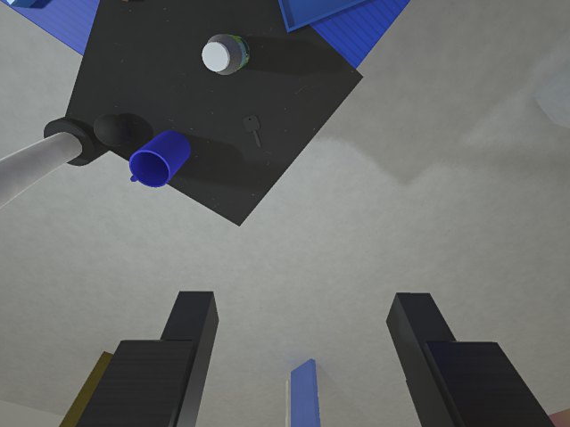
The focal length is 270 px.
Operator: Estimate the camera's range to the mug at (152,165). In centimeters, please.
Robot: 50.1 centimetres.
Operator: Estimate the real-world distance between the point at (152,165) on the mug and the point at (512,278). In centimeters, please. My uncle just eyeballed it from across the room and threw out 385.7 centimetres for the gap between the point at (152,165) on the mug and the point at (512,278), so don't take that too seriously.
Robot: 233.2 centimetres.
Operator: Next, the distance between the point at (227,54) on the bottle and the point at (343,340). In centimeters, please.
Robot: 239.9 centimetres.
